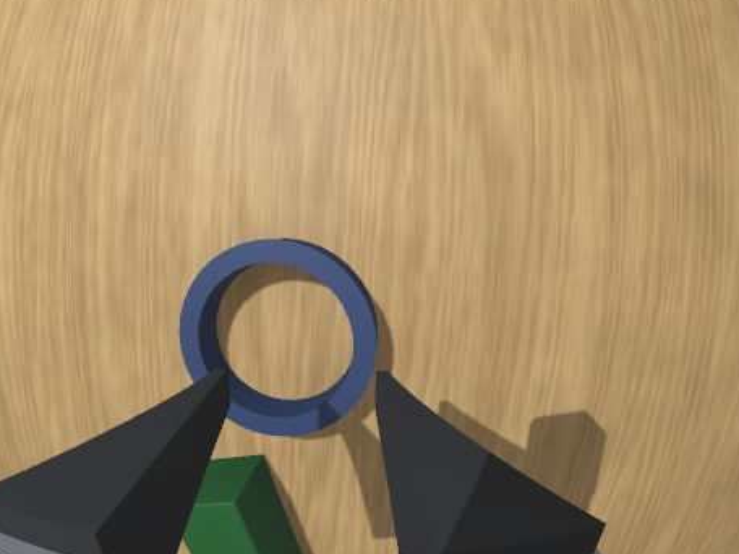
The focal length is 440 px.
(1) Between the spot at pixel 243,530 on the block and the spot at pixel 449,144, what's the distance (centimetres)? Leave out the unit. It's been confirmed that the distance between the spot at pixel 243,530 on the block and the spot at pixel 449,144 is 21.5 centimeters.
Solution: 21.5
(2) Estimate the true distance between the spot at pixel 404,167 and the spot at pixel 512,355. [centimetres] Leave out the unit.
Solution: 11.2
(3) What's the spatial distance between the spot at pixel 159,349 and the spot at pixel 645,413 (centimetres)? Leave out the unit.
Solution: 28.8
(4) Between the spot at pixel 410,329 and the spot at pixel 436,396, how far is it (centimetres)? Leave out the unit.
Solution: 3.9
